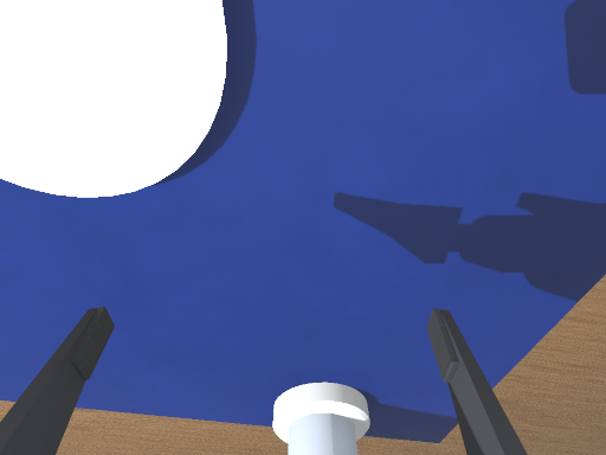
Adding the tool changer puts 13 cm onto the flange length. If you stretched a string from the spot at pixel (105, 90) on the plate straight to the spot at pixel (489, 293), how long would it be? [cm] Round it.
roughly 27 cm

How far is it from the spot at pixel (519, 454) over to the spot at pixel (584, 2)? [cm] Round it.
roughly 18 cm

